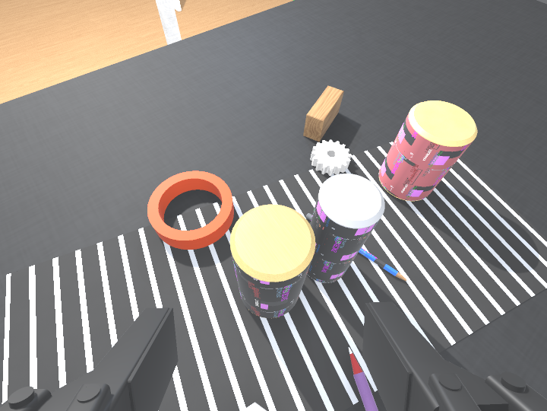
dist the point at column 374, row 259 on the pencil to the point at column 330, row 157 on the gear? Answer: 15.4 cm
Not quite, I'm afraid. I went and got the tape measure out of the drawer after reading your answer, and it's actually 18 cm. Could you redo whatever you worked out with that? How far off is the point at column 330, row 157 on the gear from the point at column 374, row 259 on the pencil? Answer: 18 cm
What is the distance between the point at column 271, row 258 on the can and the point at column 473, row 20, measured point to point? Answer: 96.4 cm
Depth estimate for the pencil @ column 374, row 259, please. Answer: 39.5 cm
